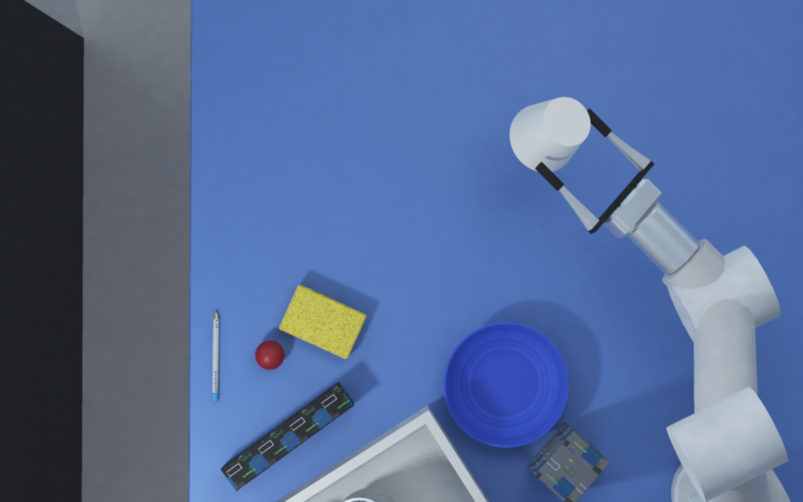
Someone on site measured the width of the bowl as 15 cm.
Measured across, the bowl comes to 15 cm.
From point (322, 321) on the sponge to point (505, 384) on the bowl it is 24 cm.
